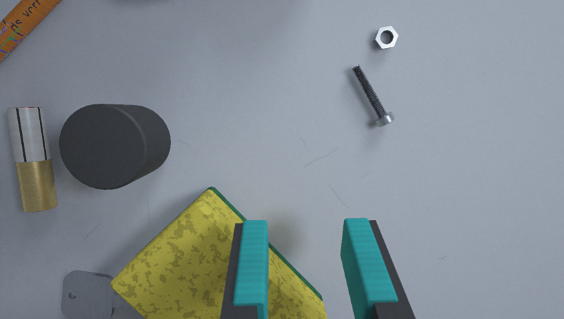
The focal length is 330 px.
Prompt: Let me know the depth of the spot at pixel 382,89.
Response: Around 6.5 in.

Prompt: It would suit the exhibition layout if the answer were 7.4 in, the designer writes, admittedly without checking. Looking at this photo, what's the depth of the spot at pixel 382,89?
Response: Around 6.5 in.

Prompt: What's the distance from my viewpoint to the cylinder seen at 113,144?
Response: Around 5.2 in.

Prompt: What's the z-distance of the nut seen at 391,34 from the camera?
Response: Around 6.2 in.

